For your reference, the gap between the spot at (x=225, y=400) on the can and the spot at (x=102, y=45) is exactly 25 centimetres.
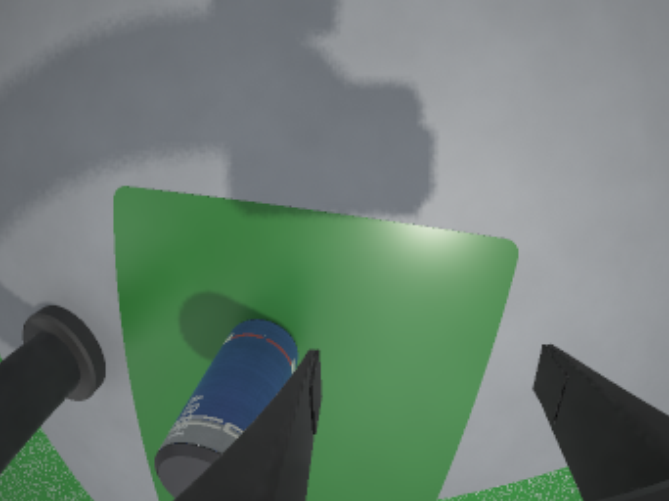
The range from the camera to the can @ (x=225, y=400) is 19 centimetres.
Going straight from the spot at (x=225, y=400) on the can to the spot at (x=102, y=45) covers 25 centimetres.
